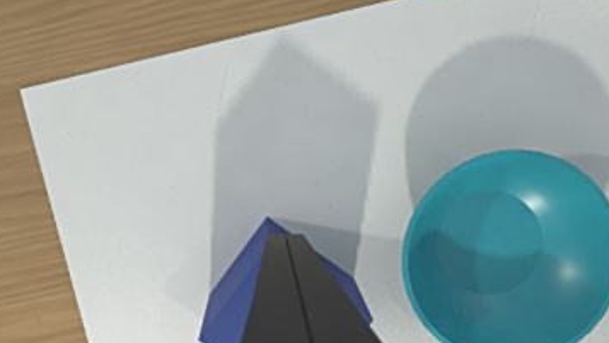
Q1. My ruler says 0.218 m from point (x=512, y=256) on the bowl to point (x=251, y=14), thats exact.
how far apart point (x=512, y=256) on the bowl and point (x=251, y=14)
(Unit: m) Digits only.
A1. 0.218

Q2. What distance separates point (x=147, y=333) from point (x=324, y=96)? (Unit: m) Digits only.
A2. 0.186

